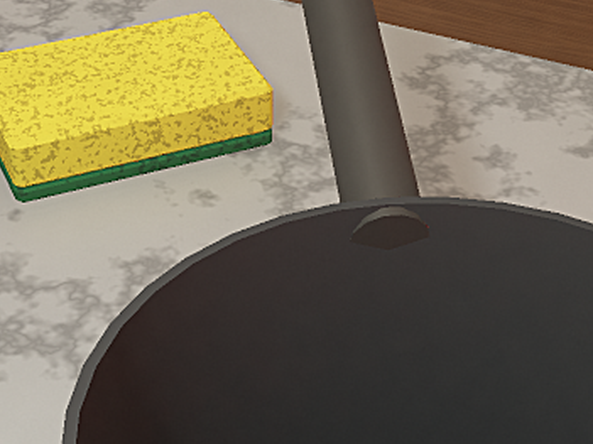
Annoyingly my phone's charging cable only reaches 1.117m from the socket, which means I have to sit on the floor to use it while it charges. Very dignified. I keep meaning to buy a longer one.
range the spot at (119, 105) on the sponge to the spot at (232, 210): 0.059m
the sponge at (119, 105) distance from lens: 0.523m
